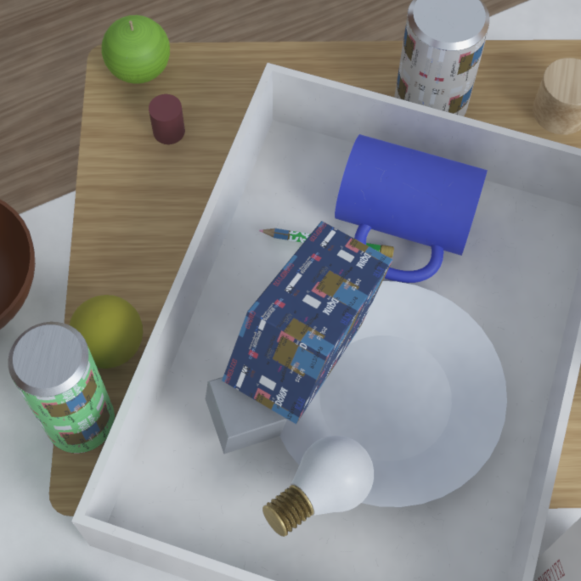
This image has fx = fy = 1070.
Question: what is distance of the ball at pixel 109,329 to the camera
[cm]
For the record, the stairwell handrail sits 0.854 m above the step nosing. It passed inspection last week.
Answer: About 80.2 cm

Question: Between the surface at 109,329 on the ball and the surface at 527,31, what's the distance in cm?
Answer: About 48.9 cm

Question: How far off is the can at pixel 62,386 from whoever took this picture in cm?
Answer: About 69.9 cm

